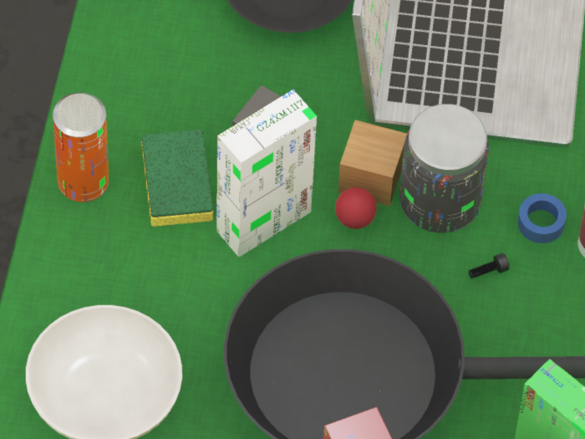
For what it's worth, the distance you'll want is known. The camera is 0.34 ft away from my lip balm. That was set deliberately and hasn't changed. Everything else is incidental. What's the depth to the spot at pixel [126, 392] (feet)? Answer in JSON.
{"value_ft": 10.8}
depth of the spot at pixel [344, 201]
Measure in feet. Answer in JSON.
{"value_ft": 11.1}
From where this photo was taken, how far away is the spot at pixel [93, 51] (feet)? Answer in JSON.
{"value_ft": 11.5}
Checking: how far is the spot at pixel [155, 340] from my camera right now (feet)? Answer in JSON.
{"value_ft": 10.9}
